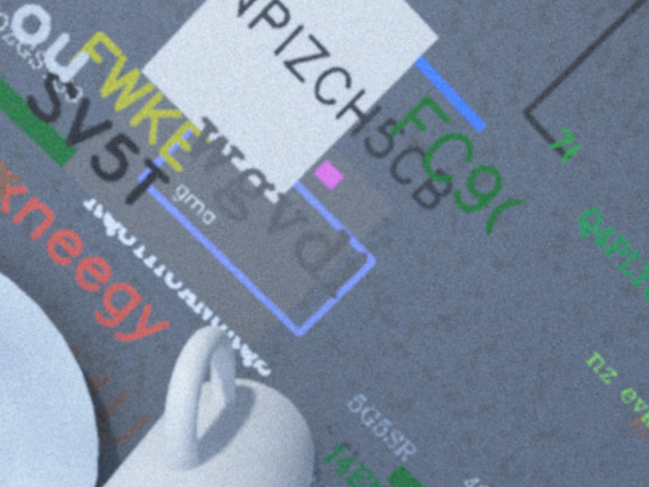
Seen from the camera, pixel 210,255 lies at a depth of 10.1 in.
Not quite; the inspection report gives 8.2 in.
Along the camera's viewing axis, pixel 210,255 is 8.2 in out.
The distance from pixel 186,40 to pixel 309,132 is 2 in.
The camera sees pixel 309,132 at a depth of 7.9 in.
